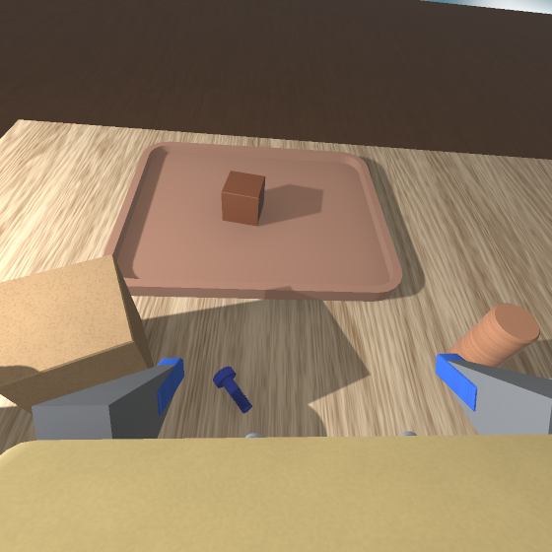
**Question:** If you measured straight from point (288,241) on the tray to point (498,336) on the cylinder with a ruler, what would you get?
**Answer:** approximately 7.3 inches

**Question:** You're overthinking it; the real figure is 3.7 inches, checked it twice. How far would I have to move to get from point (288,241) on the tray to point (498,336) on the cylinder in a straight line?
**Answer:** 3.7 inches

